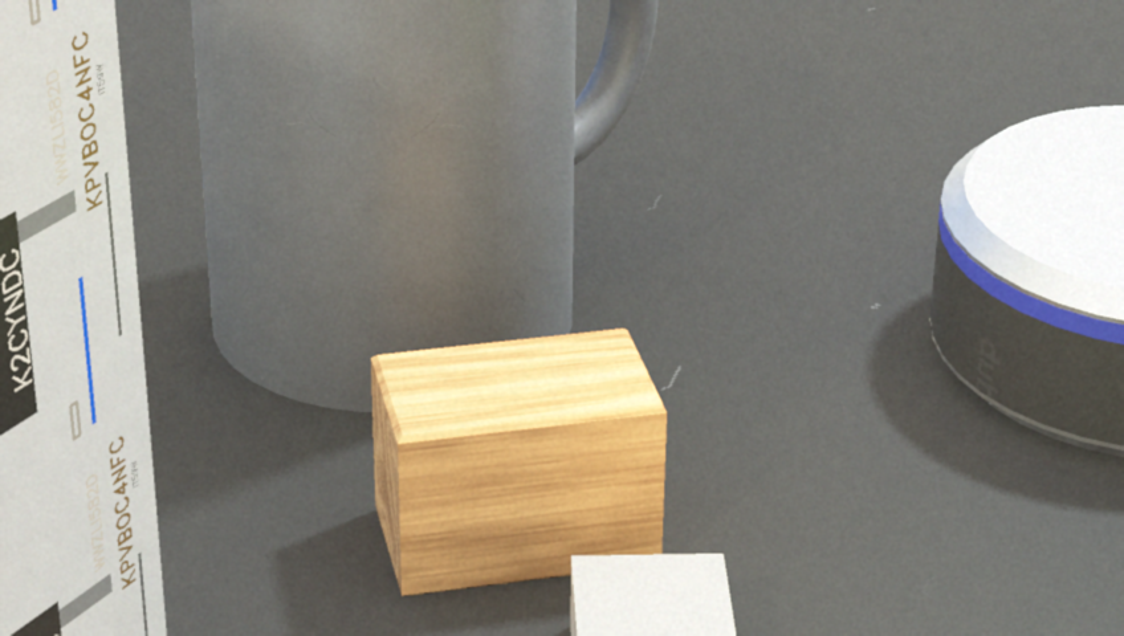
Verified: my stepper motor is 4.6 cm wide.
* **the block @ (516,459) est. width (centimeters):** 5.1
